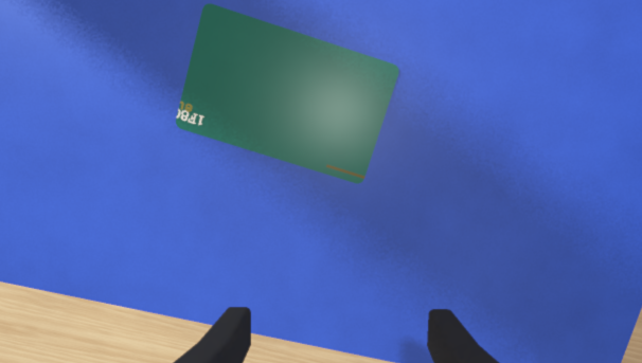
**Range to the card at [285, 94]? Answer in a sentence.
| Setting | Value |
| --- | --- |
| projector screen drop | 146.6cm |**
The distance from the camera to the card at [285, 94] is 17.8cm.

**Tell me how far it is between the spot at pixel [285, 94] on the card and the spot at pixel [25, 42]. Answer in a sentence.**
The 3D distance between the spot at pixel [285, 94] on the card and the spot at pixel [25, 42] comes to 11.1cm.

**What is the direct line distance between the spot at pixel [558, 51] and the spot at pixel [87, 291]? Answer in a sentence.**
Taking depth into account, the spot at pixel [558, 51] and the spot at pixel [87, 291] are 23.8cm apart.

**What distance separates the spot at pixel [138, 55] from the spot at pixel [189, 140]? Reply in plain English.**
Straight-line distance, the spot at pixel [138, 55] to the spot at pixel [189, 140]: 4.1cm.

